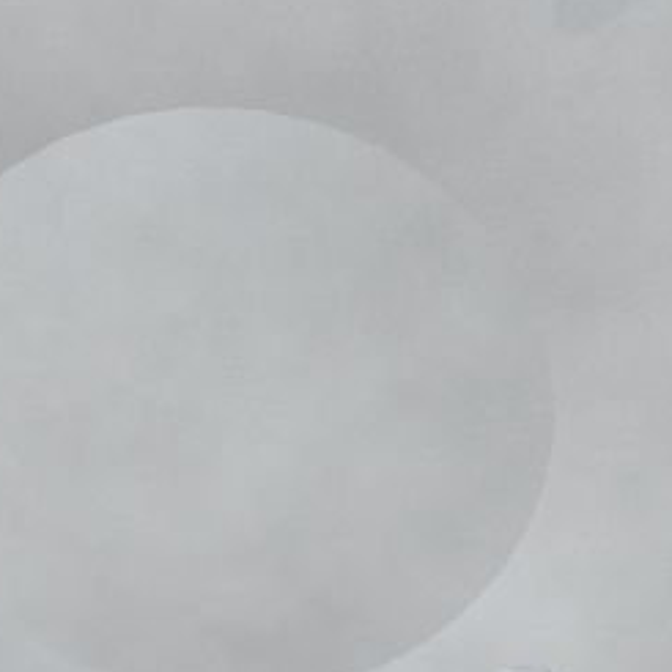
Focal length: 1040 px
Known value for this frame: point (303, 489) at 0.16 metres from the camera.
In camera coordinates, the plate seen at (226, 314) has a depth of 0.15 metres.
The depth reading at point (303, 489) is 0.16 metres.
